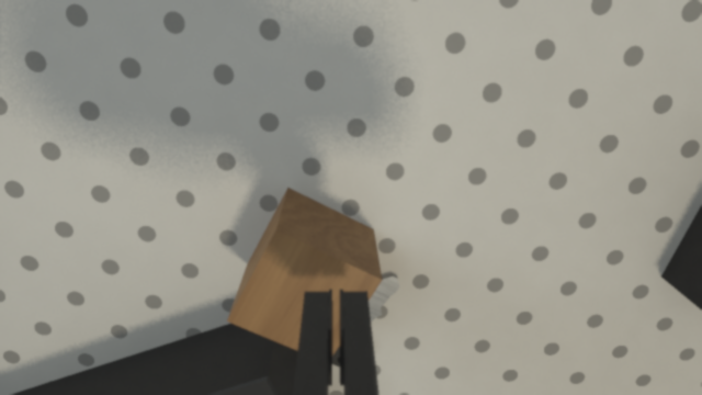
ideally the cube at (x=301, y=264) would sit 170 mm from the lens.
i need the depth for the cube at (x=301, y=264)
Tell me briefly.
Close to 148 mm.

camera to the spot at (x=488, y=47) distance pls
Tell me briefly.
Roughly 161 mm from the viewpoint.

